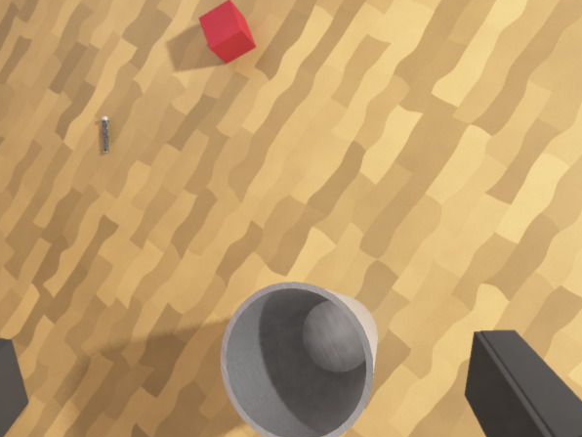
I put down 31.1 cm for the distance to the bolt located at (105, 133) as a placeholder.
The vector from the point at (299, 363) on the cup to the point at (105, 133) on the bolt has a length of 23 cm.
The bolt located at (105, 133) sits 35.7 cm from the camera.
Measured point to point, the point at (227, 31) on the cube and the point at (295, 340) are 20.7 cm apart.
